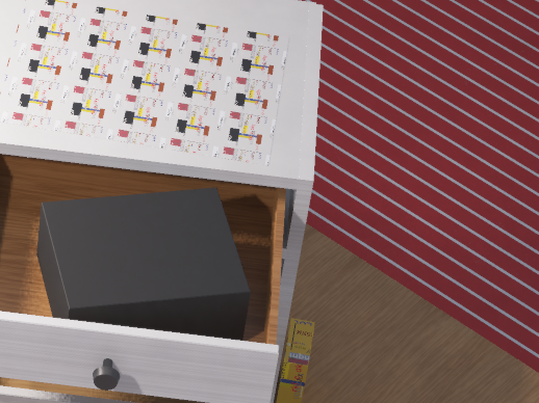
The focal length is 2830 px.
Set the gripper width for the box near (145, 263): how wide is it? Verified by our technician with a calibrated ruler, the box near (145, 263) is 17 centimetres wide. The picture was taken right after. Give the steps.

Physical span ≈ 17.0 cm (given)
There's nothing to calculate: the width is 17.0 cm.
